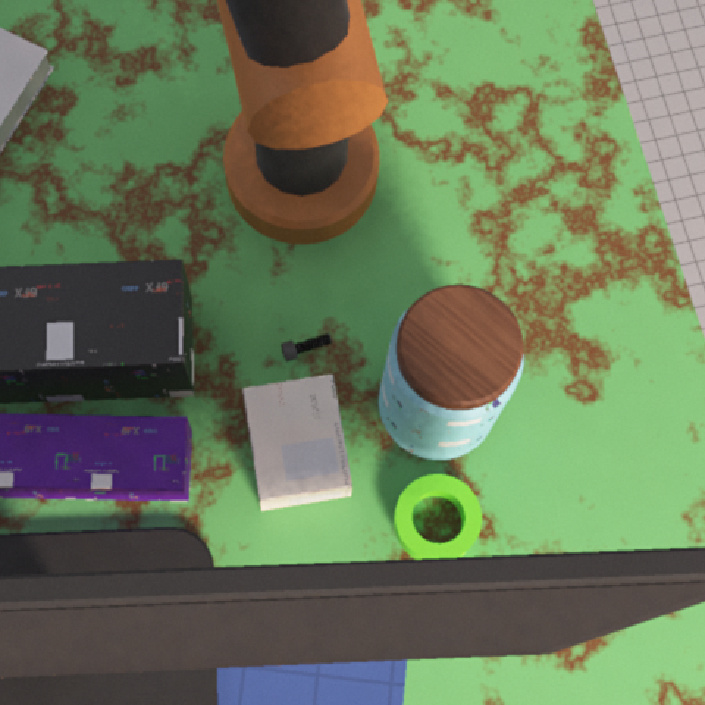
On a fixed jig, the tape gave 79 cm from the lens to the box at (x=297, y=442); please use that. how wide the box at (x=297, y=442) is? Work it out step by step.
Depth ~ 79.0 cm (as stated)
Edges: (253, 449), (343, 434)
Apparent size = sqrt((343 - 253)**2 + (449 - 434)**2) = 91 px
Focal length ~ 1330 px
Real size = depth * apparent size / focal length = 79.0 * 91 / 1330 = 5.4 cm
